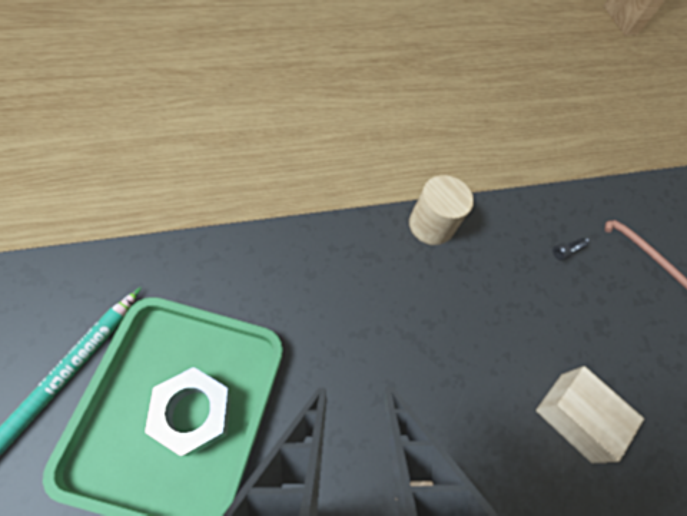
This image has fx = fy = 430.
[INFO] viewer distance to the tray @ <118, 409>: 9.8 inches
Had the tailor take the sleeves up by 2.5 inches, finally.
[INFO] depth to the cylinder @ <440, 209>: 11.6 inches
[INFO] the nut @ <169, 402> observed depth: 9.4 inches
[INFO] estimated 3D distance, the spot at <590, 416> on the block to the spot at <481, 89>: 49.3 inches
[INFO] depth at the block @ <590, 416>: 10 inches
